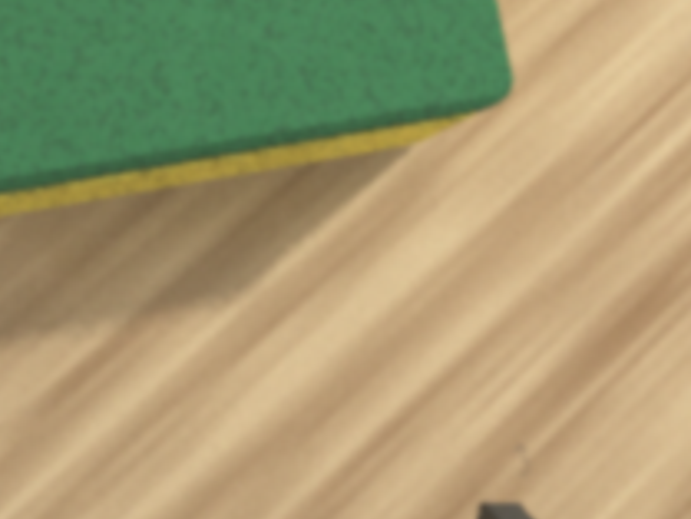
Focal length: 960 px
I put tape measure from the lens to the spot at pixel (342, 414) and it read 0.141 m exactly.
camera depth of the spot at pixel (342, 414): 0.141 m.
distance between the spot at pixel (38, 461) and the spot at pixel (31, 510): 0.007 m.
